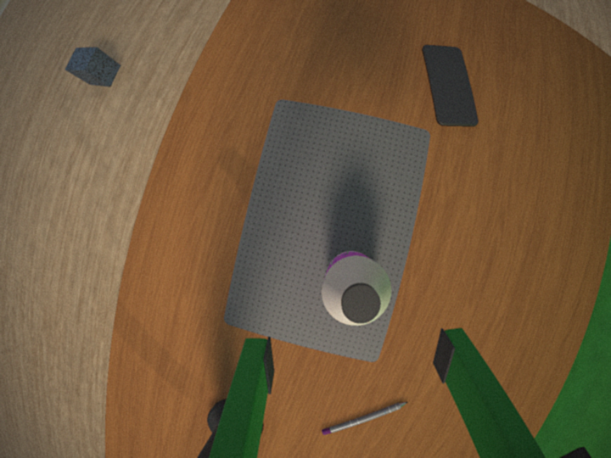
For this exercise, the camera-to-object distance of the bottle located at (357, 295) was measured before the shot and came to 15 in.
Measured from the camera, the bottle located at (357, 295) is 15 in away.
